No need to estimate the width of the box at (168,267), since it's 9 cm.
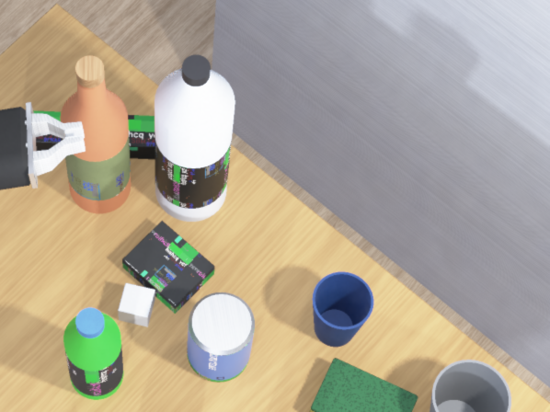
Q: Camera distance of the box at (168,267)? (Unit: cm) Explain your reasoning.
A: Physical size ≈ 9.0 cm (as stated)
Edges: (141, 242), (196, 291)
Apparent size = sqrt((196 - 141)^2 + (291 - 242)^2) = 74 px
Focal length ≈ 1530 px
Distance = focal length * physical size / apparent size = 1530 * 9.0 / 74 = 186.1 cm
